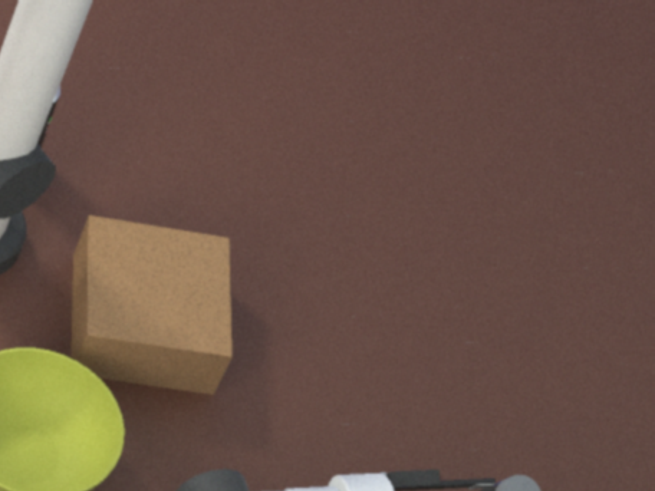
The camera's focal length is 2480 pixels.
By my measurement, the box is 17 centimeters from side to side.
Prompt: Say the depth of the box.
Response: 264 centimeters

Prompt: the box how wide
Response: 17 centimeters

